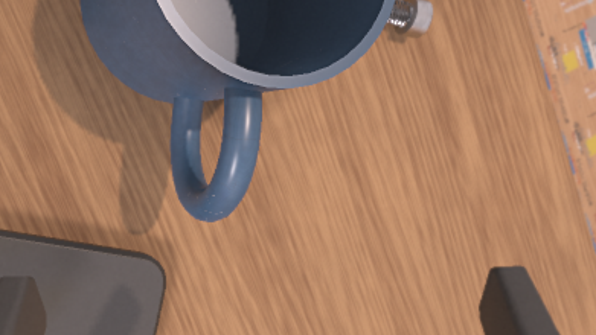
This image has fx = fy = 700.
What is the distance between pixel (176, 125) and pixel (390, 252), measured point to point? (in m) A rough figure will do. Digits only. 0.11
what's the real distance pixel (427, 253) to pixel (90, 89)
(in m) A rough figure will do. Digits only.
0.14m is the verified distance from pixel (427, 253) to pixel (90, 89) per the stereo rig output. 0.14
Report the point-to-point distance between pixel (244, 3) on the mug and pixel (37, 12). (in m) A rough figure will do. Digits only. 0.07
